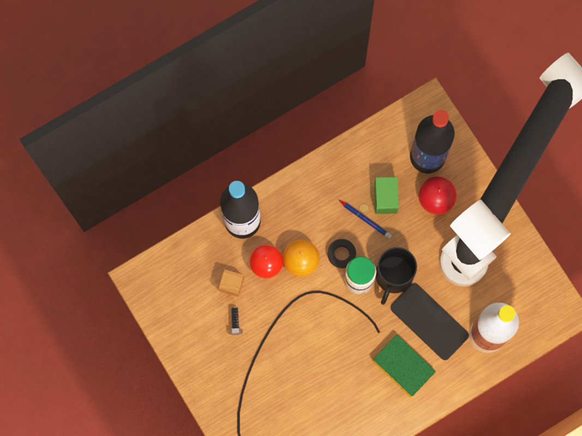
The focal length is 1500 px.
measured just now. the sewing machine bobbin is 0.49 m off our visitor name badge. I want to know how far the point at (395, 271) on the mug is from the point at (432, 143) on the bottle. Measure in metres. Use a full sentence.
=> Between the point at (395, 271) on the mug and the point at (432, 143) on the bottle, the distance is 0.31 m.
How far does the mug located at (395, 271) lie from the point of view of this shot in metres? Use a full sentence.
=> The mug located at (395, 271) has a depth from the camera of 3.11 m.
